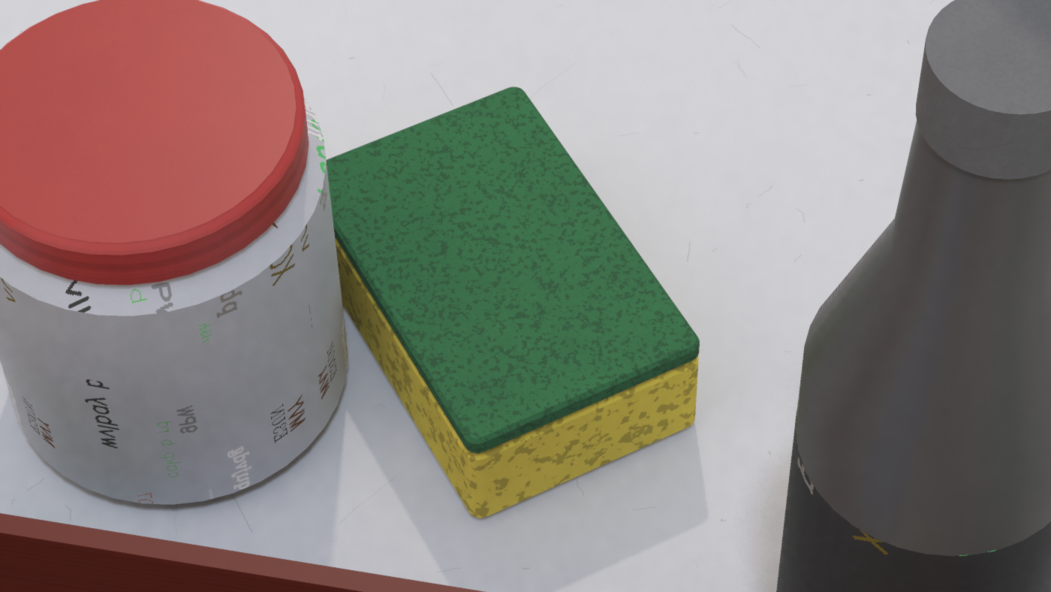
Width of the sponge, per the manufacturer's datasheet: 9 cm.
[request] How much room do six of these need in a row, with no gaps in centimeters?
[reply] 54 cm.
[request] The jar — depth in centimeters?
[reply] 75 cm.
